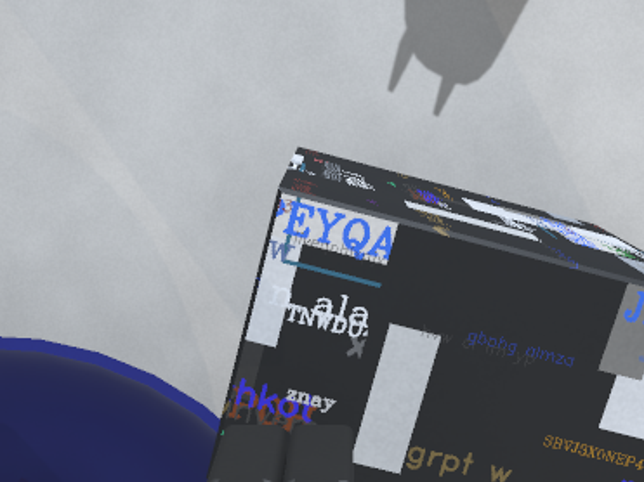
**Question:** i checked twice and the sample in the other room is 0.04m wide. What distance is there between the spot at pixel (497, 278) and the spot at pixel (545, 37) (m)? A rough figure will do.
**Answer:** 0.1m

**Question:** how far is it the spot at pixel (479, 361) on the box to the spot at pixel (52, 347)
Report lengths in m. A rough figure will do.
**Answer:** 0.1m

